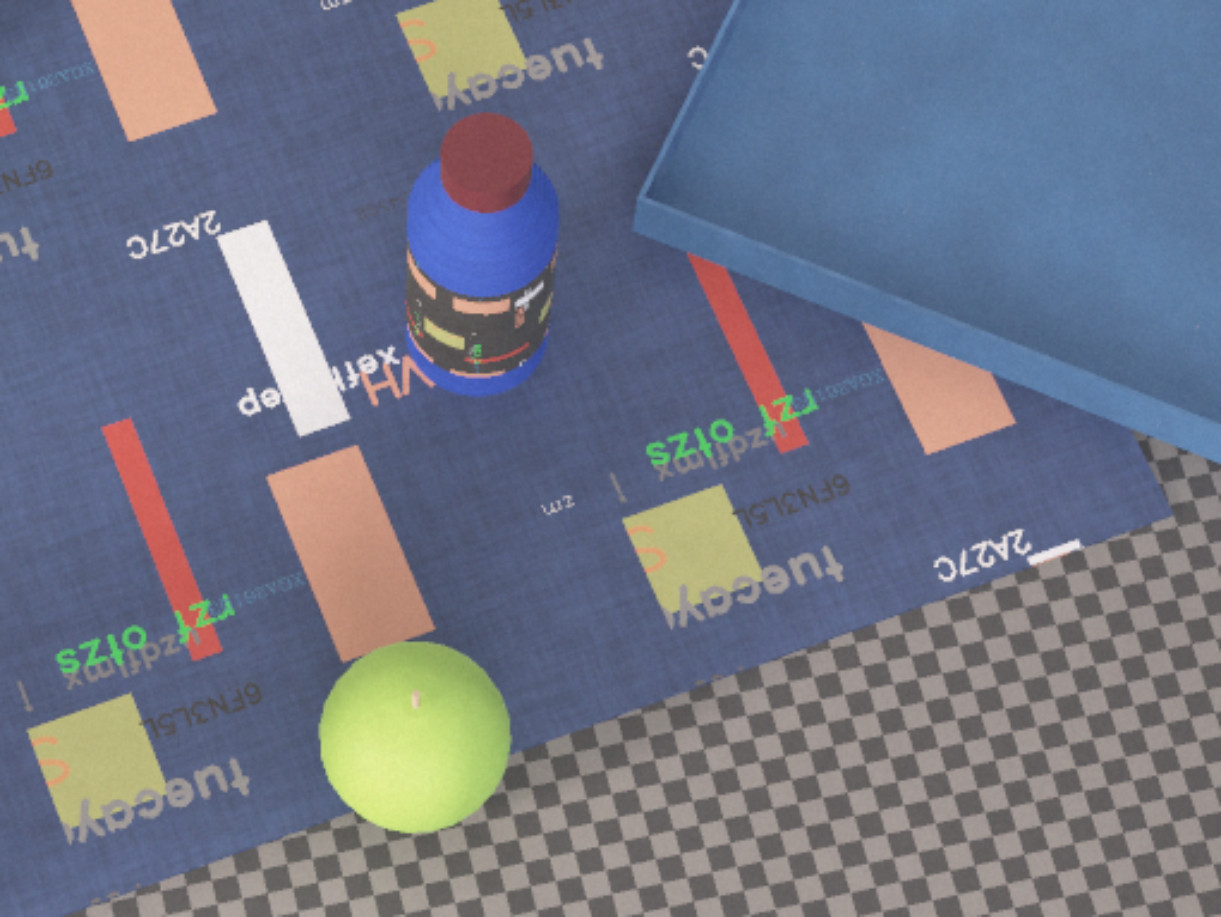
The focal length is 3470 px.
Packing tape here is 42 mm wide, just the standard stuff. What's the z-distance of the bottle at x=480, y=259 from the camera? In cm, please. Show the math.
Actual size ≈ 4.9 cm
Edge pixels: (408, 253), (554, 253)
Size in pixels = 554 - 408 = 146 px
Distance = focal length · actual size / size in pixels = 3470 · 4.9 / 146 = 116.5 cm
